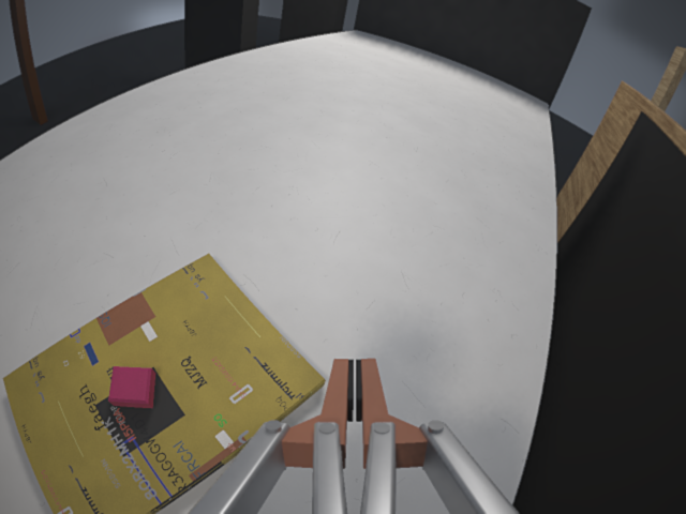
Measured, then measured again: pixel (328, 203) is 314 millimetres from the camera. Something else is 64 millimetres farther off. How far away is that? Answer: 378 millimetres
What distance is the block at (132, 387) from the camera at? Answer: Approx. 153 millimetres
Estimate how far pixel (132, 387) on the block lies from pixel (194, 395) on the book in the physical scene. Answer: Approx. 36 millimetres
